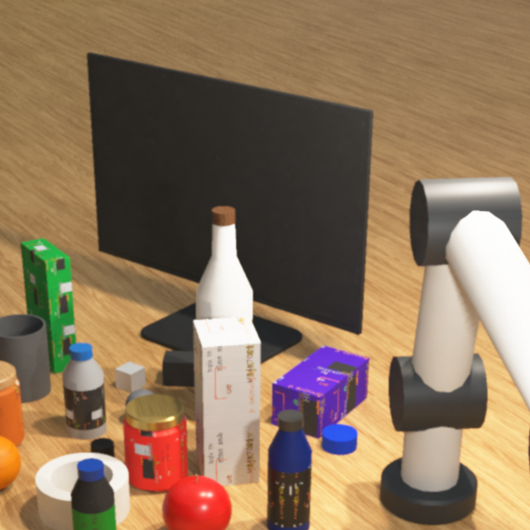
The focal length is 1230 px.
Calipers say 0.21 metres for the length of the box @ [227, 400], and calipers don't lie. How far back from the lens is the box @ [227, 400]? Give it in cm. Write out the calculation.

Physical span = 21.0 cm (as stated)
Edges: (226, 318), (230, 484)
Span in pixels = √((230 − 226)² + (484 − 318)²) = 166 px
Distance from the camera = focal length × physical span / span in pixels = 1230 × 21.0 / 166 = 155.6 cm
